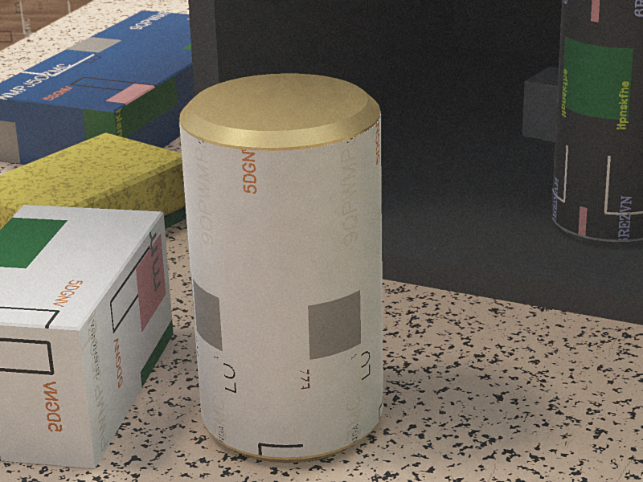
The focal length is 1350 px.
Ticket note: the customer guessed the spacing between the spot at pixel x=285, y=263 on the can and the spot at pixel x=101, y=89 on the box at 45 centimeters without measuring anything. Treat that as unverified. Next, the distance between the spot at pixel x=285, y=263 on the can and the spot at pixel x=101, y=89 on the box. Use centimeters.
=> approximately 32.8 centimeters
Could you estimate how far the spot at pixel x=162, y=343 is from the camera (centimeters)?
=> approximately 53.9 centimeters
